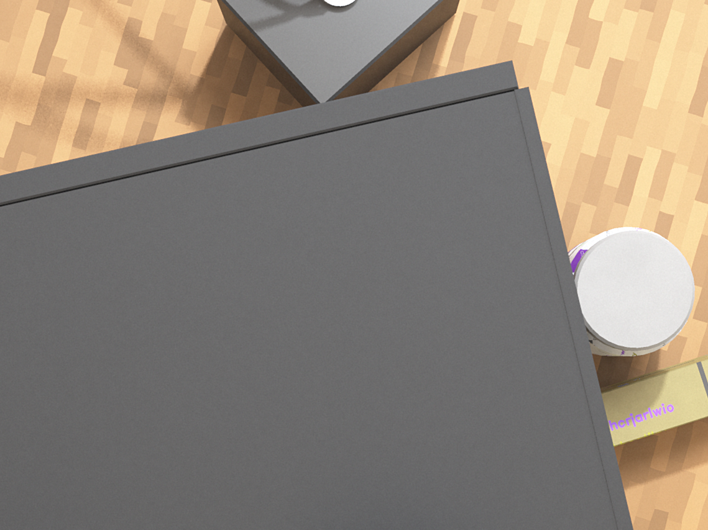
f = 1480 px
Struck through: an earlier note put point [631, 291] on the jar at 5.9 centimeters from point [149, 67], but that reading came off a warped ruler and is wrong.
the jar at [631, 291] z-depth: 94 centimeters
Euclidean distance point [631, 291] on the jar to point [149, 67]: 37.7 centimeters
